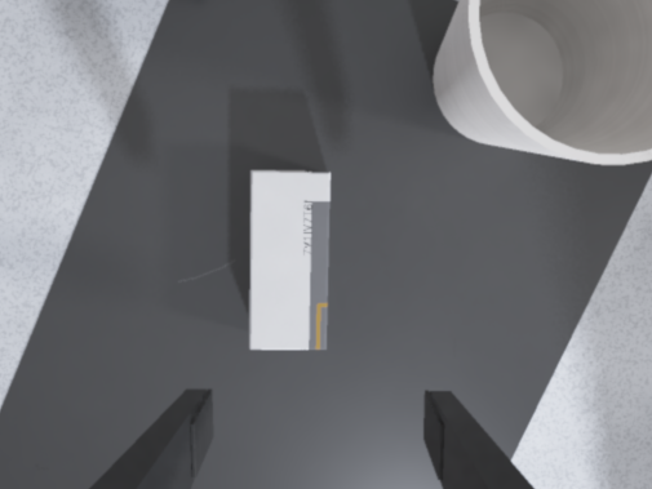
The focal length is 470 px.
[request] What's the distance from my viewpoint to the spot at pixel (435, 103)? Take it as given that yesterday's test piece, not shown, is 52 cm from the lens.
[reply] 22 cm.
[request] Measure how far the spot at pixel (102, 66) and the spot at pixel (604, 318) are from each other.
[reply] 27 cm.
